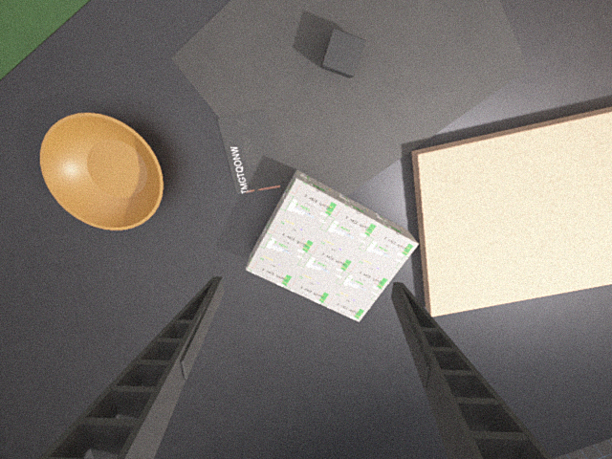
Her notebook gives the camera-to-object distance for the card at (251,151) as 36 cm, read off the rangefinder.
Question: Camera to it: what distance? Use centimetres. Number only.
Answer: 36

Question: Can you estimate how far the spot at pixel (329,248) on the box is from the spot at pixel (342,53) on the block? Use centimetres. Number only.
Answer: 19.6

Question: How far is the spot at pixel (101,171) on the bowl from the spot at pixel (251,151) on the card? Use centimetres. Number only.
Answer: 17.3

